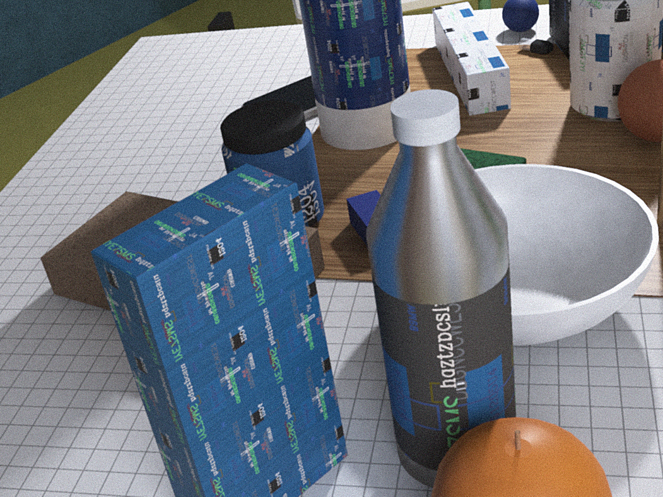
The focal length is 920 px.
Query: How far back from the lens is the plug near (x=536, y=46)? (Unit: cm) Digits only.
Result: 95
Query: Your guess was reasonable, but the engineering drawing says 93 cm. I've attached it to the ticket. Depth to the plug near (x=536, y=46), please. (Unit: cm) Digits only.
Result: 93
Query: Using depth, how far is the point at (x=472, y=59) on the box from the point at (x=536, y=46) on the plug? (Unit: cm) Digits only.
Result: 11.5
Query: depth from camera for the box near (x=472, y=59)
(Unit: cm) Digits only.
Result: 84.9
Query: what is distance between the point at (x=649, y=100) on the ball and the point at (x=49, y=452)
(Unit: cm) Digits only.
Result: 50.7
